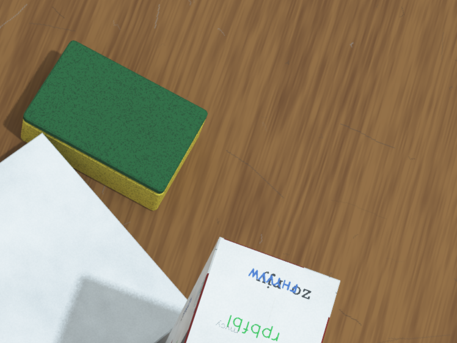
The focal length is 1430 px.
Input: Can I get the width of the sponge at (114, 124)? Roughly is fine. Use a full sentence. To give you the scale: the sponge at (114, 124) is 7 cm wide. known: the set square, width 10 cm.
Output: Measured across, the sponge at (114, 124) comes to 7 cm.
